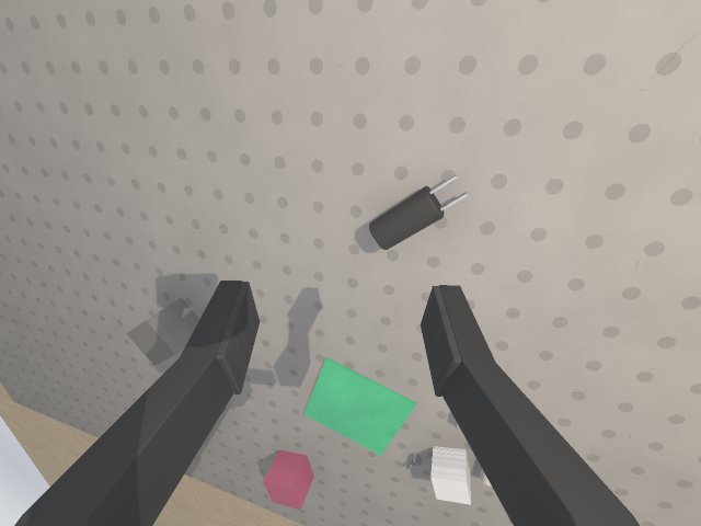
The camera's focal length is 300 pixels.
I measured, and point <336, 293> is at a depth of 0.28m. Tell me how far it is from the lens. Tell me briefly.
Depth: 0.28m.
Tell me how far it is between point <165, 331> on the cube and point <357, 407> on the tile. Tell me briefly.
It comes to 0.222m.
